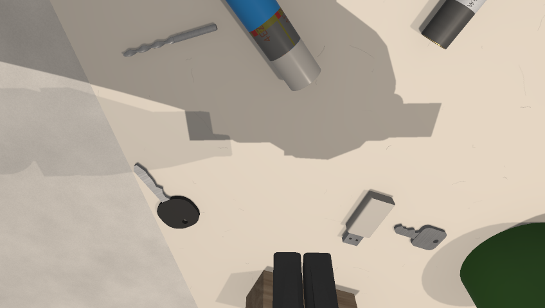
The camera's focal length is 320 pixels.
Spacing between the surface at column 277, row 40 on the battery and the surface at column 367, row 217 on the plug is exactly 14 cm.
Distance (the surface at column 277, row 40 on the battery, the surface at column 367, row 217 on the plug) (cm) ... 14
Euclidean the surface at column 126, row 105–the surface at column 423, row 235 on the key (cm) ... 22.6
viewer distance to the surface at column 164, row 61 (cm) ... 17.2
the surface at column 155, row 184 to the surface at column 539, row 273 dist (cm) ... 26.4
